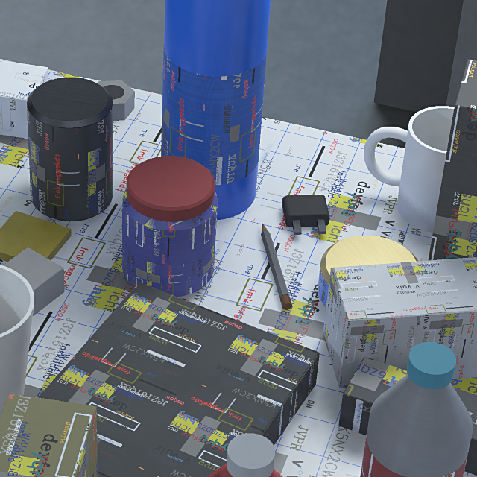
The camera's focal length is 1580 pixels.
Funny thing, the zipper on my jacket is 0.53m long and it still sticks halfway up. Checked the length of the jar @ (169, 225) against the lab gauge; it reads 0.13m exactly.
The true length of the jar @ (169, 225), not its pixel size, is 0.13m.
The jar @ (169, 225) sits 1.45m from the camera.
